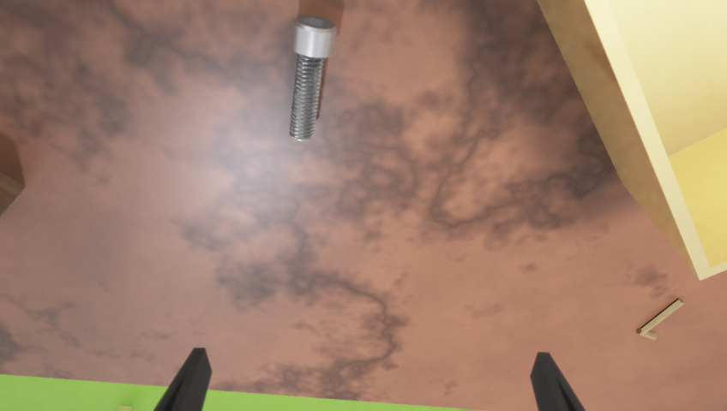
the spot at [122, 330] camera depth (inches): 13
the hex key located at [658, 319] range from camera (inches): 13
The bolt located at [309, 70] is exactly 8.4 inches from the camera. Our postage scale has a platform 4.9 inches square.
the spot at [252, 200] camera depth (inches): 10.6
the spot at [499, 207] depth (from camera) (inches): 10.9
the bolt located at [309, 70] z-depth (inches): 8.4
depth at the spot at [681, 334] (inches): 13.6
